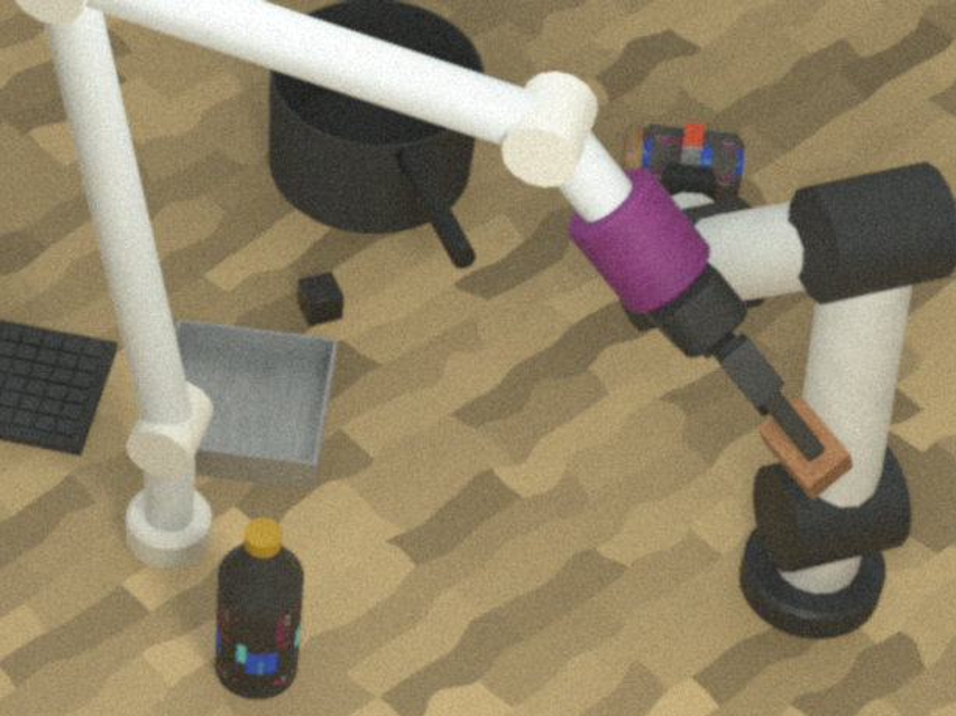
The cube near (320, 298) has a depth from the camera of 2.77 meters.
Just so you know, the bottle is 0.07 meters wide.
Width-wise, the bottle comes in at 0.07 meters.
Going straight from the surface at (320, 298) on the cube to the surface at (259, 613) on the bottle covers 0.45 meters.
